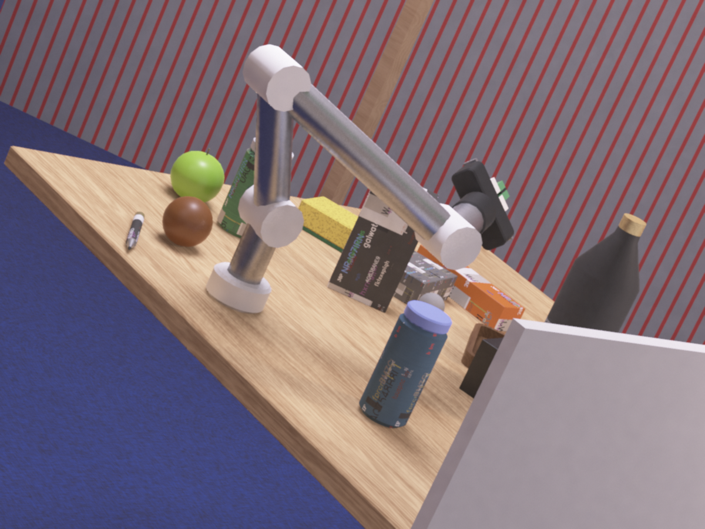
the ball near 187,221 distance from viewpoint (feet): 8.6
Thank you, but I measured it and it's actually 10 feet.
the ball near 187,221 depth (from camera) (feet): 10
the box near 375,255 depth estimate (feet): 10.4
